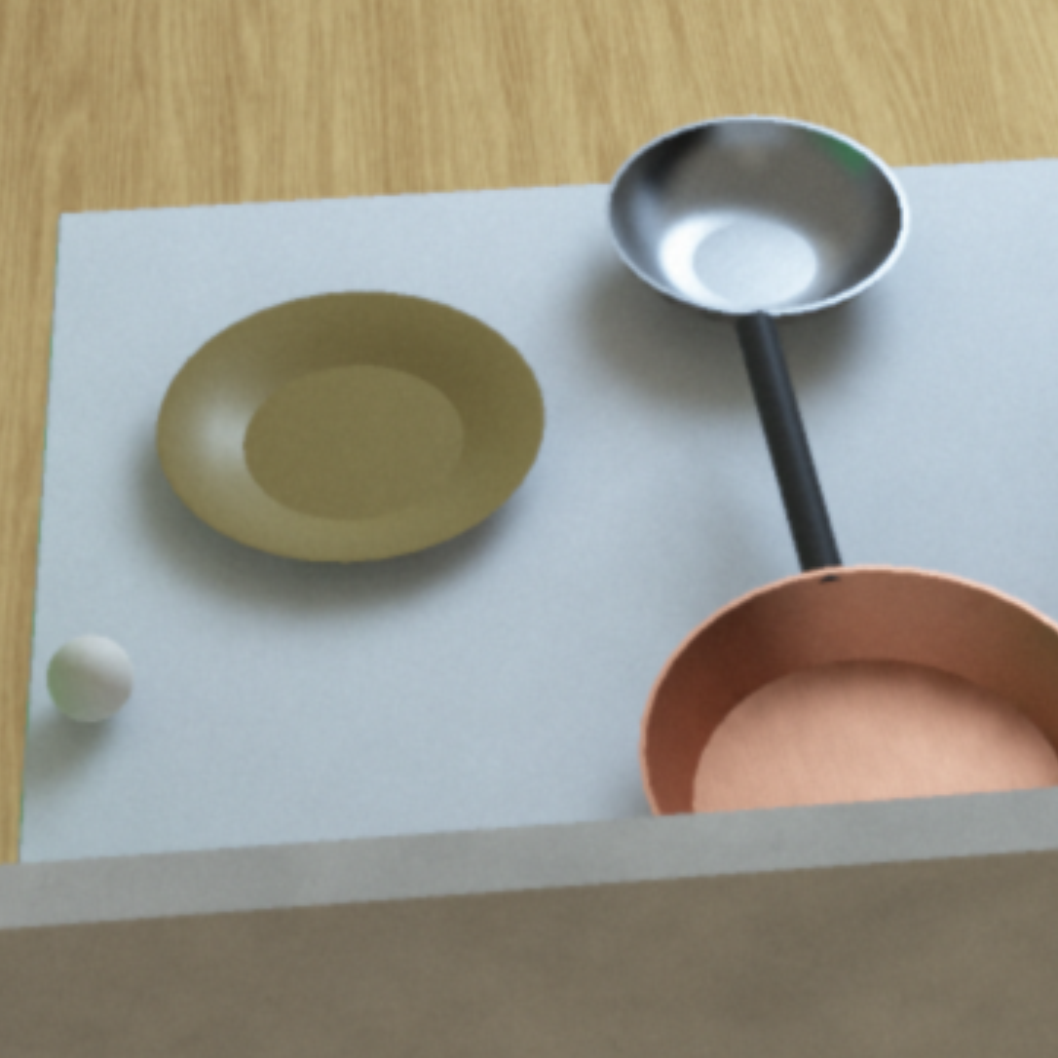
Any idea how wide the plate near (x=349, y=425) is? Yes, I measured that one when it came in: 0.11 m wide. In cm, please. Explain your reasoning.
Actual size ≈ 11.0 cm (as stated)
So the width is 11.0 cm.
